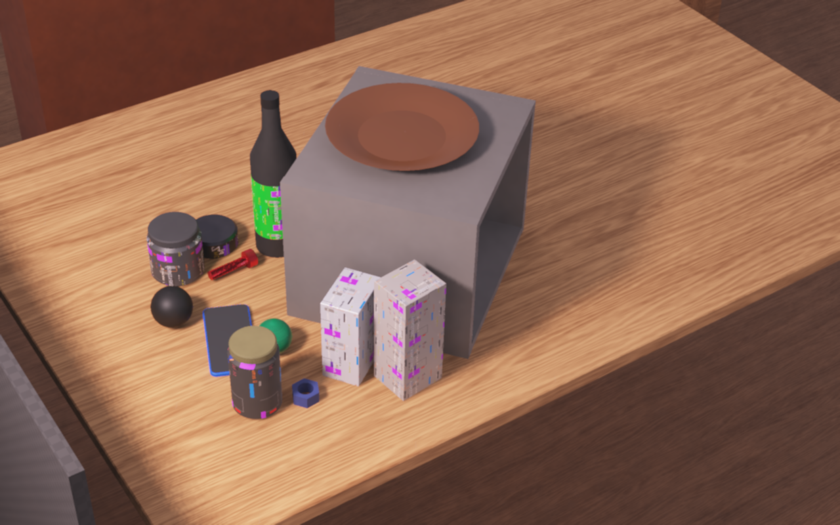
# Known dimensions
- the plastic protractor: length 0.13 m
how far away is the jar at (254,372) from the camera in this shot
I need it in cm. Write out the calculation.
True span ≈ 14.0 cm
Endpoints: (252, 325), (257, 418)
Apparent span = √((257 − 252)² + (418 − 325)²) = 93 px
Focal length ≈ 1360 px
Distance = focal length × true span ÷ apparent span = 1360 × 14.0 ÷ 93 = 204.7 cm
